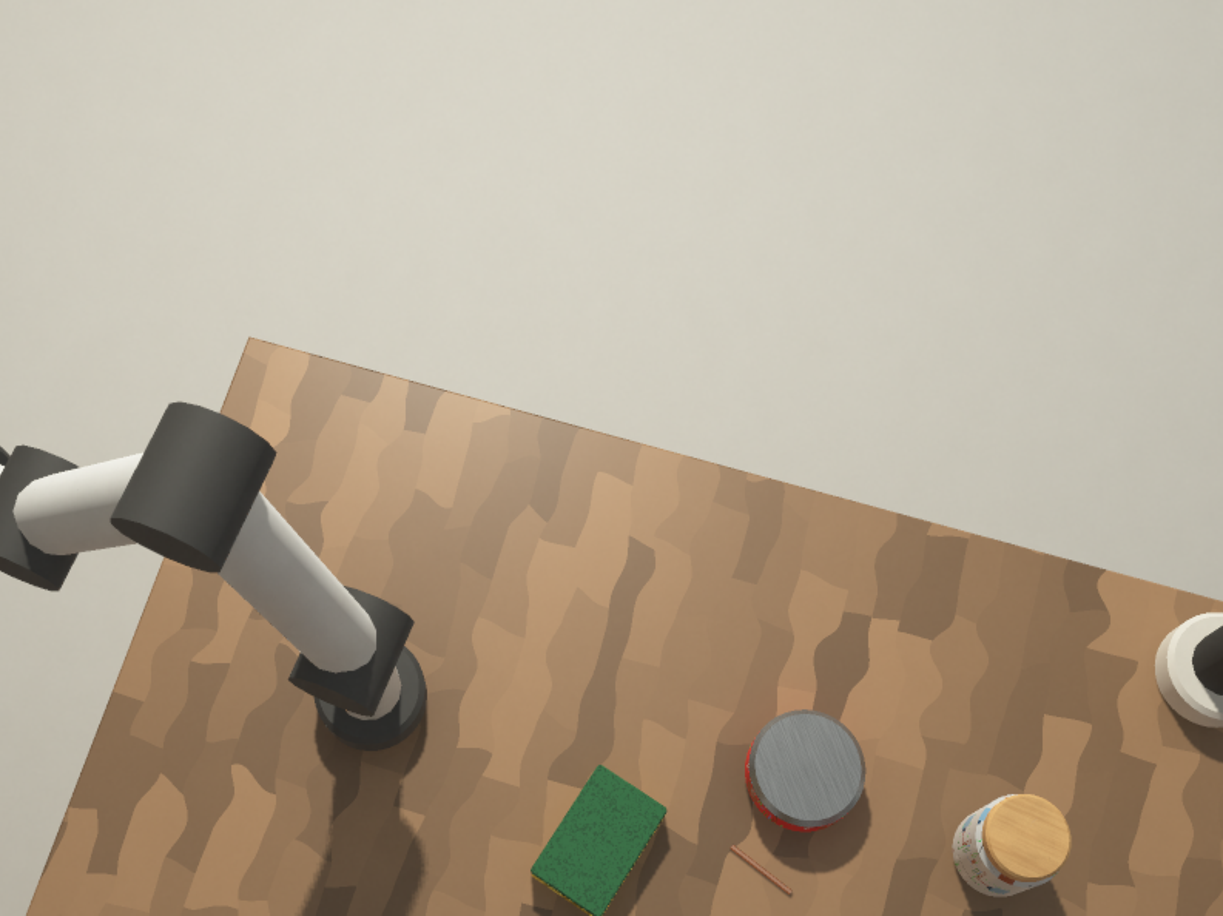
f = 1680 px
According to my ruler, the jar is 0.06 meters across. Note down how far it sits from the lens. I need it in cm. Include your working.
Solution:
Real size: about 6.0 cm (given)
Opposite edges: (990, 802), (1032, 886)
Size in the image = sqrt((1032 - 990)^2 + (886 - 802)^2) = 94 px
Distance = focal length * real size / size in the image = 1680 * 6.0 / 94 = 107.2 cm
